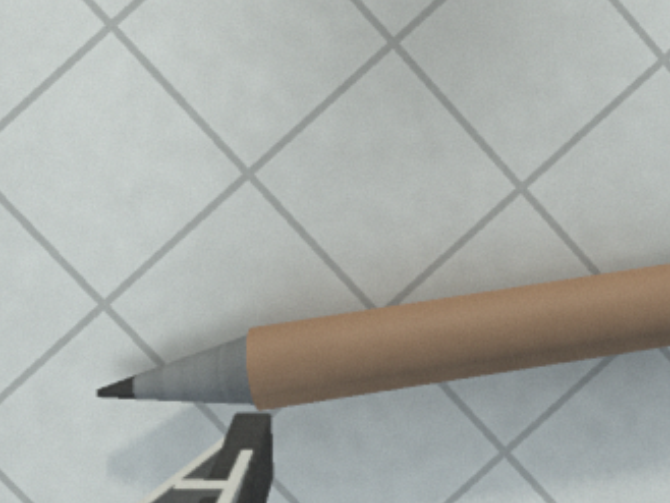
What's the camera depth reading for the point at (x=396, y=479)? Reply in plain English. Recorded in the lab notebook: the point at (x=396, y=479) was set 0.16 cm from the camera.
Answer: I think there's been a mix-up: it looks like 0.157 m, not 0.16 cm.
